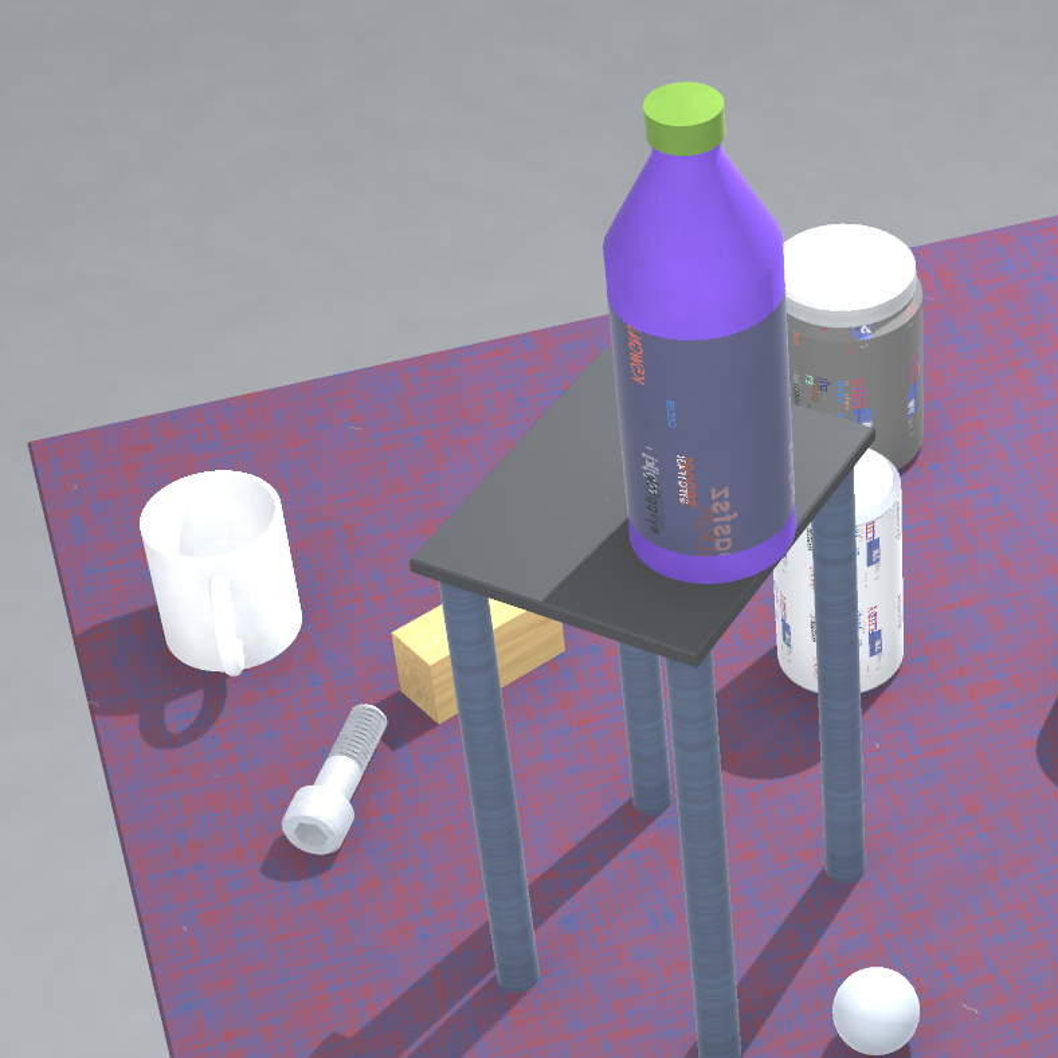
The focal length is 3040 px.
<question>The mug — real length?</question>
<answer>108 millimeters</answer>
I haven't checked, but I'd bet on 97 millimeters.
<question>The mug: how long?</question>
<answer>108 millimeters</answer>
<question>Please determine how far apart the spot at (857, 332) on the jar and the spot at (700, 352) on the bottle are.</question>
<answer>476 millimeters</answer>
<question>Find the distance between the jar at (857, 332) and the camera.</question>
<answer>1631 millimeters</answer>
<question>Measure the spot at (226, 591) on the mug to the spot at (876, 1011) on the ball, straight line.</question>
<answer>415 millimeters</answer>
